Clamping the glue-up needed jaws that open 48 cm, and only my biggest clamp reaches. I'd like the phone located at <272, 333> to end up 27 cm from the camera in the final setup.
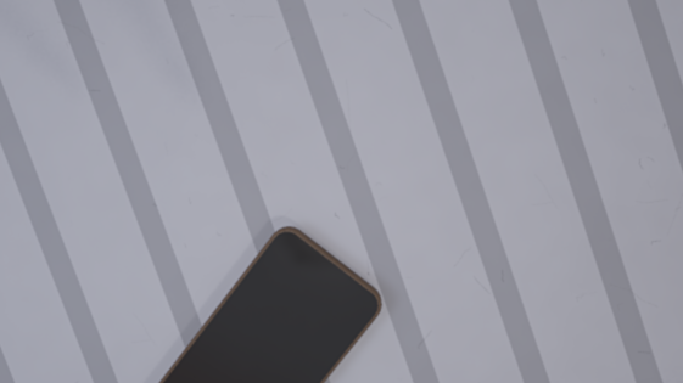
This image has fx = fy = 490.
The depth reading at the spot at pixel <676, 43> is 25 cm.
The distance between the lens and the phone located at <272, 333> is 26 cm.
